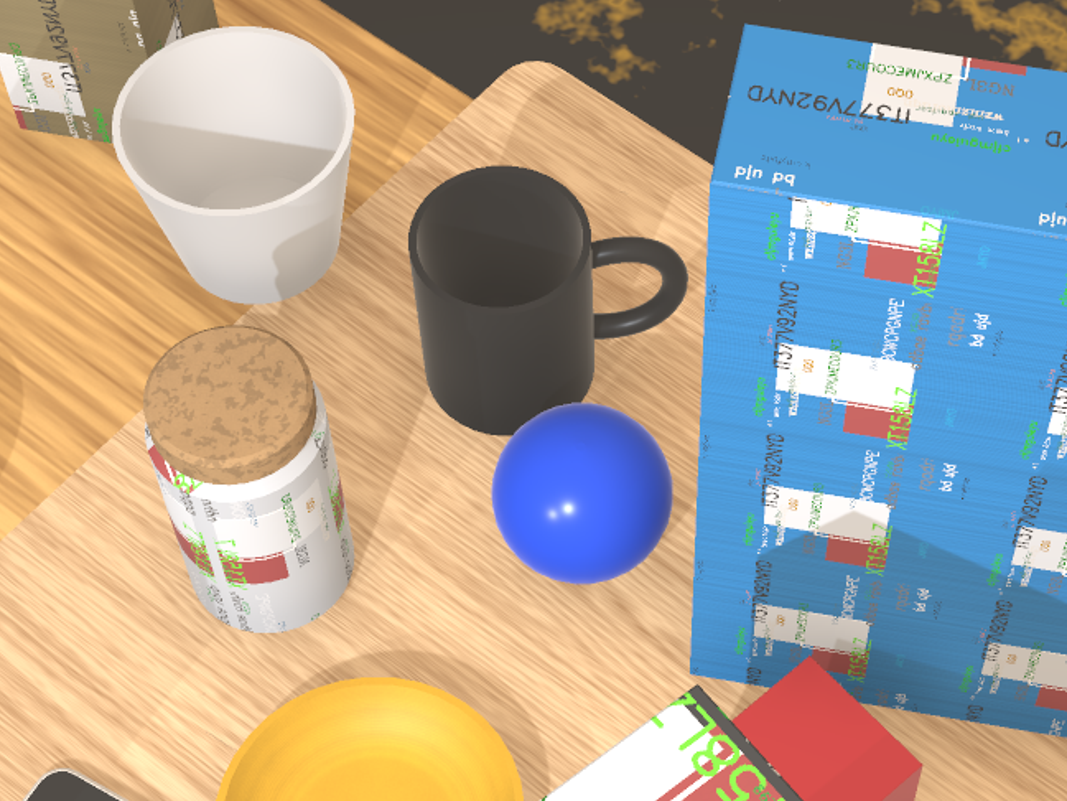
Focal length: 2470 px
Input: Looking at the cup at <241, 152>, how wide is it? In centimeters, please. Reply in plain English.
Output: Maybe 9 cm.
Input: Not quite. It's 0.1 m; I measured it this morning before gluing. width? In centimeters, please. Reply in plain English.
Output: 10 cm wide.
